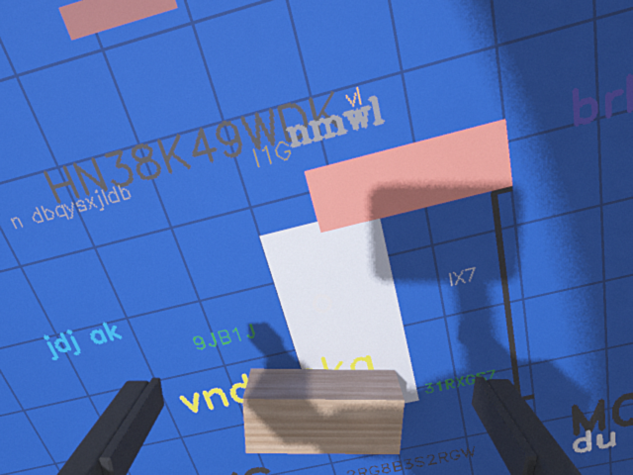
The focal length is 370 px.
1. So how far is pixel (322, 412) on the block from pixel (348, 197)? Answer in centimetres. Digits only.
9.7
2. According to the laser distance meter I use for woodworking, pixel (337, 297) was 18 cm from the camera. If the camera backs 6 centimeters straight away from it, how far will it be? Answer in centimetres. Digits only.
24
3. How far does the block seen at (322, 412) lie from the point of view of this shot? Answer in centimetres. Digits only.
17.3
